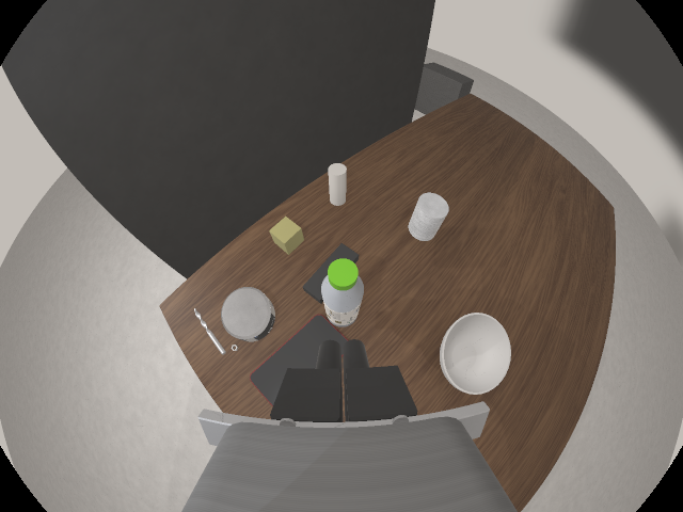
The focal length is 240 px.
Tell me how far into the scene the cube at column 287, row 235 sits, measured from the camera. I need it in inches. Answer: The cube at column 287, row 235 has a depth from the camera of 15.7 in.
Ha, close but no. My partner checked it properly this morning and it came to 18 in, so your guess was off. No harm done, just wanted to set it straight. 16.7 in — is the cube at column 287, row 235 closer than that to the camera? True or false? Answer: false
